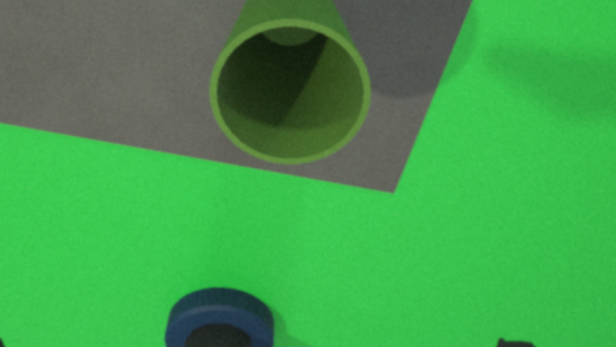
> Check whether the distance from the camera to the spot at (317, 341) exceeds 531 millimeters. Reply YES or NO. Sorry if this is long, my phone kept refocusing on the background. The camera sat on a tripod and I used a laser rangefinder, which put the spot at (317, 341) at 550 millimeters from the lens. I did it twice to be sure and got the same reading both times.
YES.
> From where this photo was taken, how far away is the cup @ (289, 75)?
343 millimeters.
